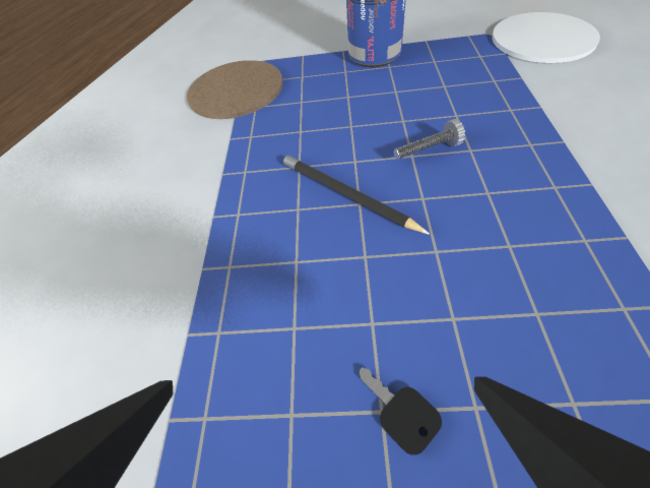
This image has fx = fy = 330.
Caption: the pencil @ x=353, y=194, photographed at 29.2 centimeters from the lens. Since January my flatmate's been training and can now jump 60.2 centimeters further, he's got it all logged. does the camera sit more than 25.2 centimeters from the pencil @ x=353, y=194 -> Yes
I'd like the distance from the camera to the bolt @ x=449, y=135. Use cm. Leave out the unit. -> 31.4
